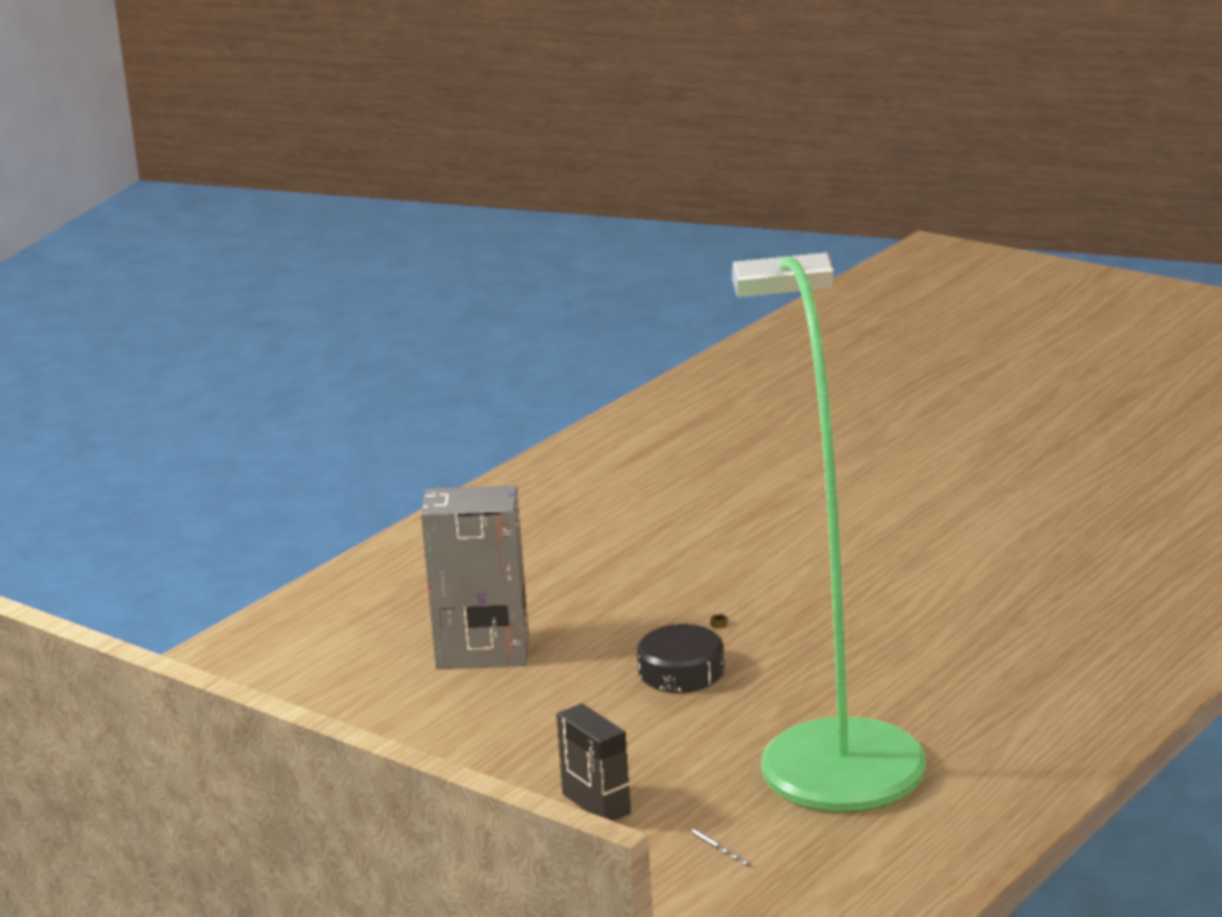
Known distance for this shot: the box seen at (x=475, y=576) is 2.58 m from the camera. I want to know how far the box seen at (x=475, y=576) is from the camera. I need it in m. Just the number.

2.58

